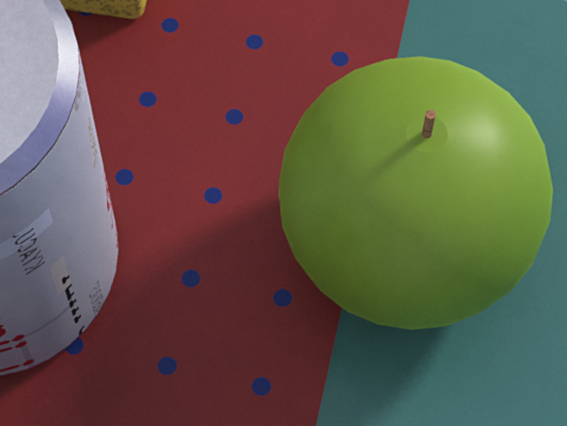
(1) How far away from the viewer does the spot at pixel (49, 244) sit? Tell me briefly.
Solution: 362mm.
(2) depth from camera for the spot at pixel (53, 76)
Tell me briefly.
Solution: About 333mm from the camera.
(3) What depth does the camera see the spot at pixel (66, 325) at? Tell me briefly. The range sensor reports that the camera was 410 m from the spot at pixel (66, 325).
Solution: About 406mm, going by the photo. Is 410 m a typo?
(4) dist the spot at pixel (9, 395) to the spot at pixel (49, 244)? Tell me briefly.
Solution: My estimate is 72mm.
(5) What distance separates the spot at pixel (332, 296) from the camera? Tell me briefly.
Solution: Its depth is about 398mm.
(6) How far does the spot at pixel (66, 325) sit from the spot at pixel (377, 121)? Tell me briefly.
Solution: Estimated: 101mm.
